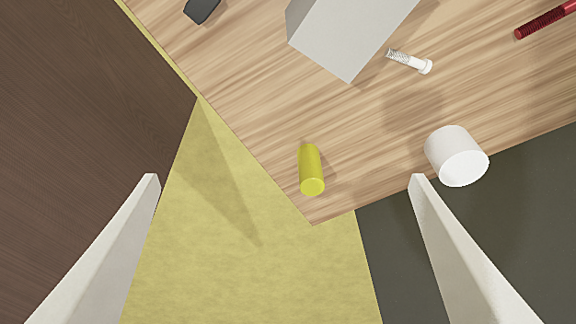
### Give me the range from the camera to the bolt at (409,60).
276 mm

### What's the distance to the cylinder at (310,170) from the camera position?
304 mm

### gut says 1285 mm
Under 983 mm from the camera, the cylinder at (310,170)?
yes

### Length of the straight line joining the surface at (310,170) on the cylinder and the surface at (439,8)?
167 mm

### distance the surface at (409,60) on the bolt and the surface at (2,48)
642 mm

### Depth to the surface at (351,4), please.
189 mm

